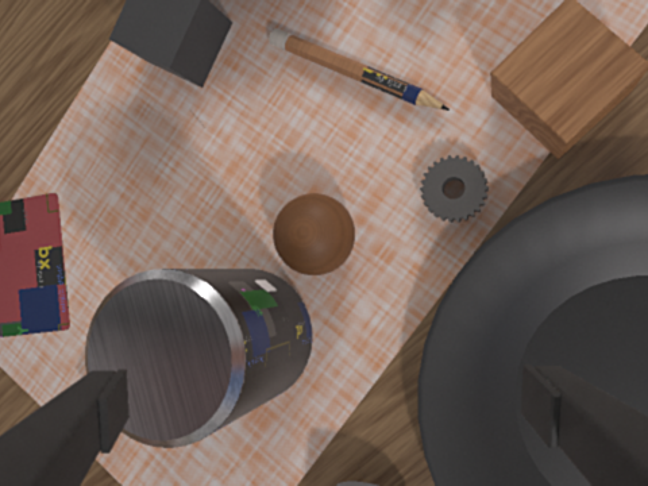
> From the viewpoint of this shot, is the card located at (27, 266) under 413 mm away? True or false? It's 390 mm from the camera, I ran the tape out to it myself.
True.
